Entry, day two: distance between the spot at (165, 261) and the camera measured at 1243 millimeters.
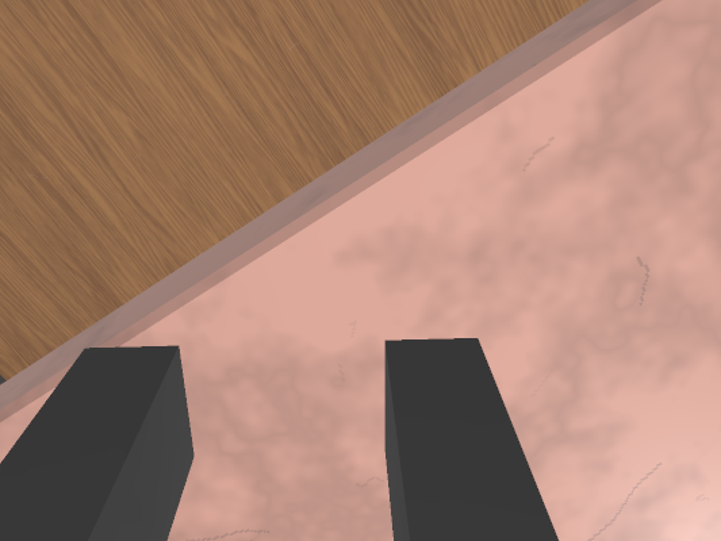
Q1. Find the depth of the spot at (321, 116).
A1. 1154 millimeters.

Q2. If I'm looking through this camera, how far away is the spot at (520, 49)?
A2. That's 175 millimeters.

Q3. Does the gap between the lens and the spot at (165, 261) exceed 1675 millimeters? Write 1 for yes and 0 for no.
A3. 0

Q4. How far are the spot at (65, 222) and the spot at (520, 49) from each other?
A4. Straight line: 1184 millimeters.

